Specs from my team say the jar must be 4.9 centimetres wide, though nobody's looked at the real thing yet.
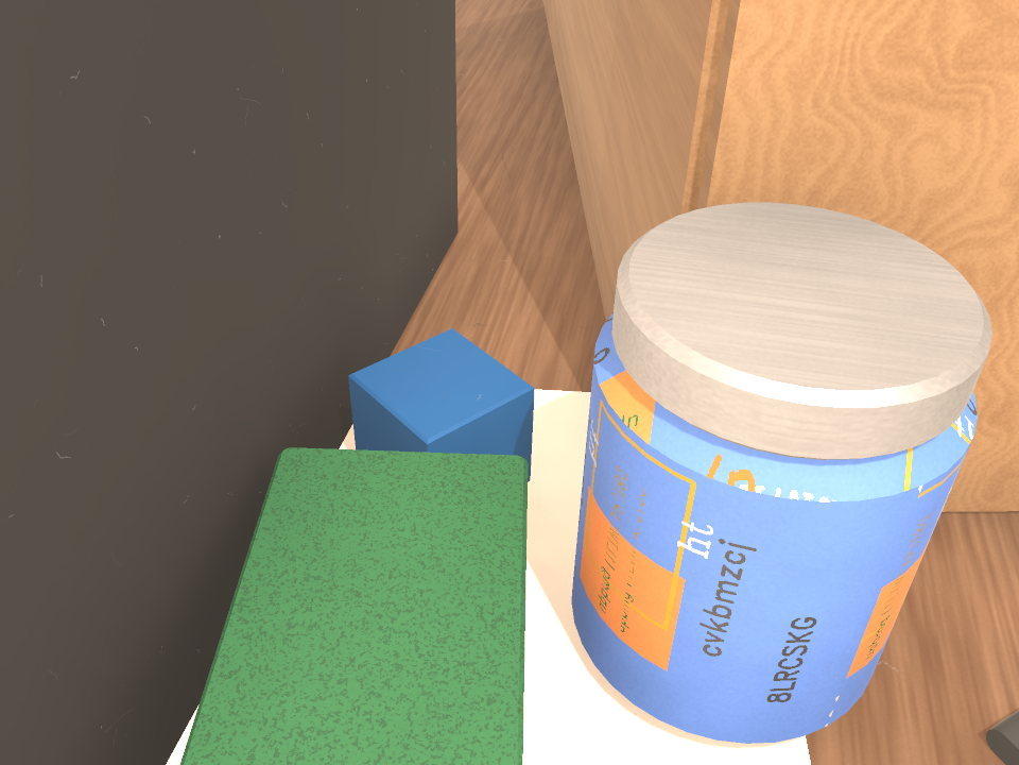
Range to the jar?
About 16.3 centimetres.
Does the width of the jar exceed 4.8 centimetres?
Yes.
